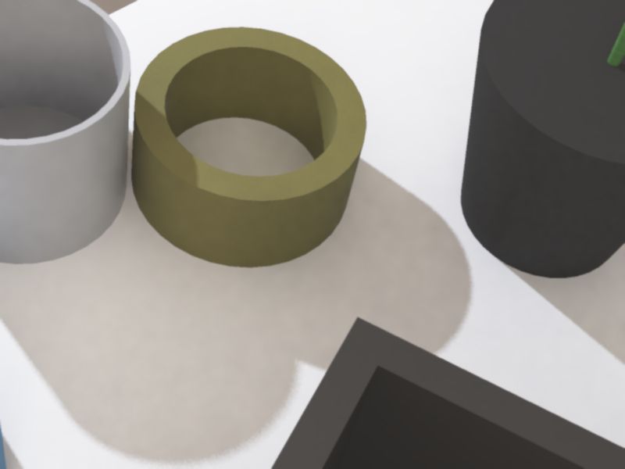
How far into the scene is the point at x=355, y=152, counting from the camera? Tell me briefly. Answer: 51.9 centimetres from the camera.
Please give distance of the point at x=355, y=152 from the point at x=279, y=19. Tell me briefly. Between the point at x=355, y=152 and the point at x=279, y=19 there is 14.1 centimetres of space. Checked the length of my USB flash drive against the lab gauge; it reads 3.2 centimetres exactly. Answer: It's 14.1 centimetres.
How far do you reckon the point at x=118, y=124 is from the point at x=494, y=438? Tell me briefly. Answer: It comes to 20.9 centimetres.
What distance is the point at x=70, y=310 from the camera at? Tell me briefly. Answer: The depth is 50.7 centimetres.
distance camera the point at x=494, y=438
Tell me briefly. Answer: It's 37.1 centimetres away.
